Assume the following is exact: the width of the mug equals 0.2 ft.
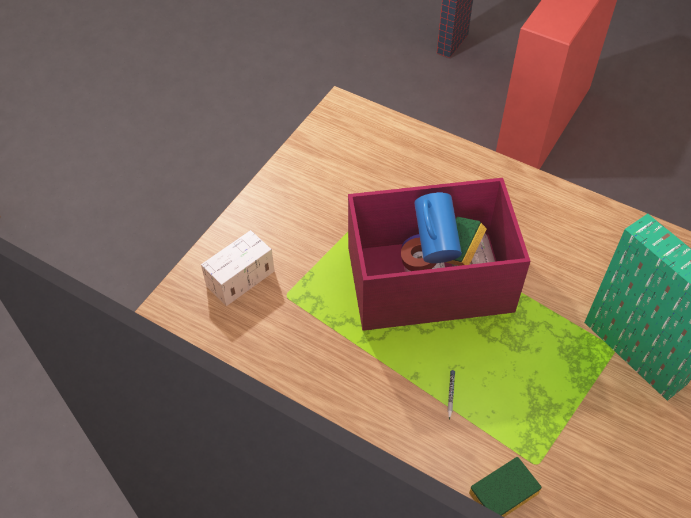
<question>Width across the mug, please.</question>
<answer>0.2 ft</answer>
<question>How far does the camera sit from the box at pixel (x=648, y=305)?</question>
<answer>4.1 ft</answer>
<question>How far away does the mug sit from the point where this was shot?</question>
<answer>4.3 ft</answer>
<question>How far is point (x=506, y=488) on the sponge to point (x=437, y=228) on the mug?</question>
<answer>1.3 ft</answer>
